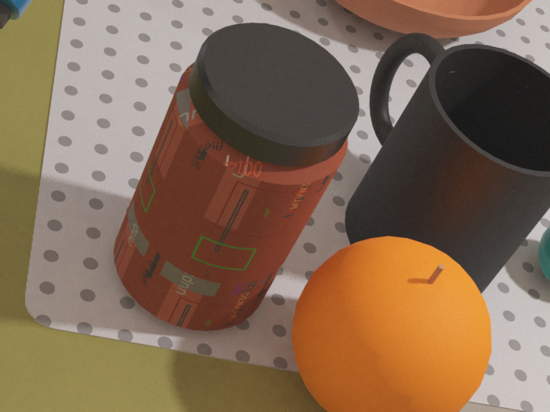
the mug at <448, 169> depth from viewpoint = 52 cm
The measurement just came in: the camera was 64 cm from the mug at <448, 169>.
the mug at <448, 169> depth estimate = 64 cm
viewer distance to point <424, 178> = 65 cm
